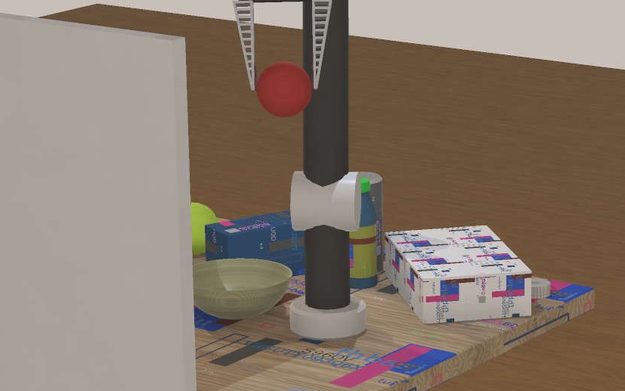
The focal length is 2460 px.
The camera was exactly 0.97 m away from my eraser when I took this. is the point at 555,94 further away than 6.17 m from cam yes
